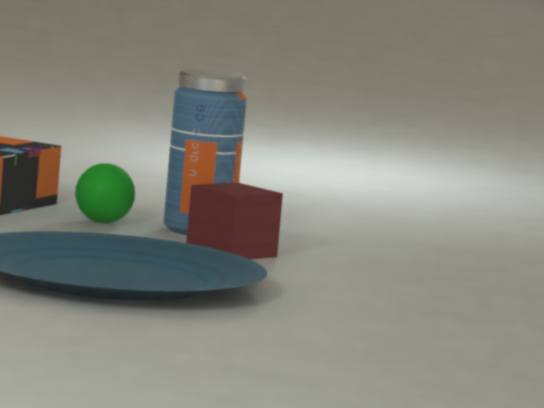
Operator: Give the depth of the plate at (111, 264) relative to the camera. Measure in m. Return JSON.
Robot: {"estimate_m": 2.62}
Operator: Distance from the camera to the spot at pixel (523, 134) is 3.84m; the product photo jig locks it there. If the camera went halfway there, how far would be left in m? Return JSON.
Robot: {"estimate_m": 1.92}
